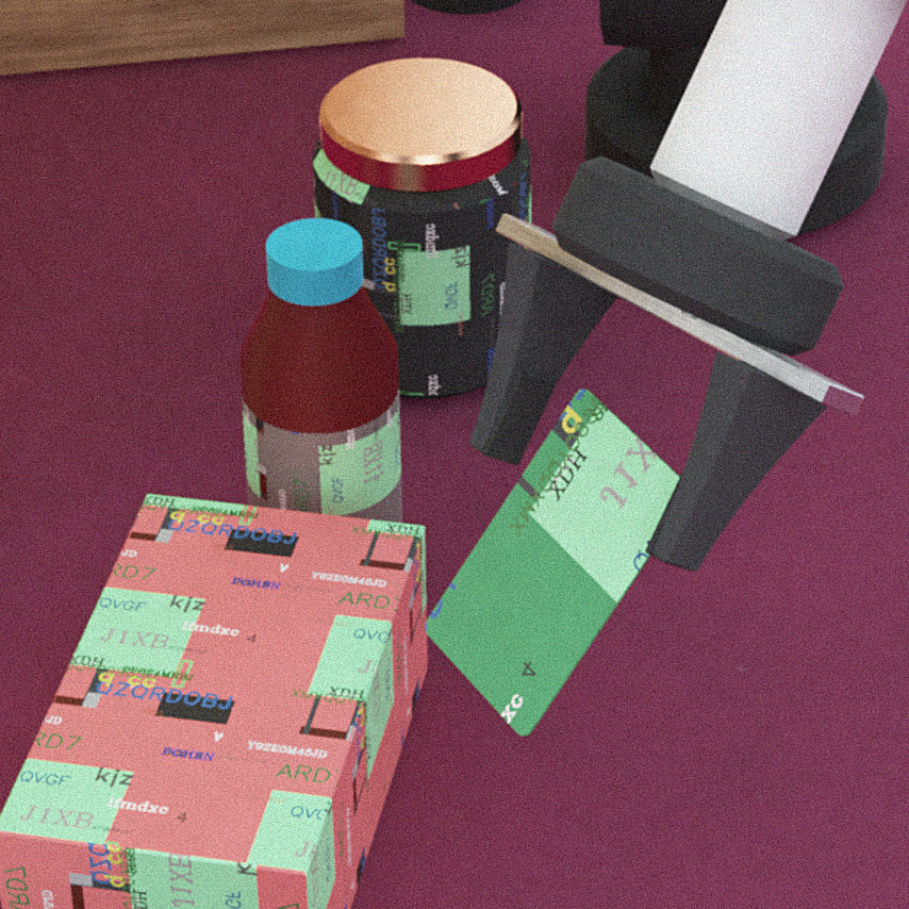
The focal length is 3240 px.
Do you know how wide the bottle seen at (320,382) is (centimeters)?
5
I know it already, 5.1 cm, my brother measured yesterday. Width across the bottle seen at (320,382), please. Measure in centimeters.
5.1
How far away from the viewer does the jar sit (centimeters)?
115.6
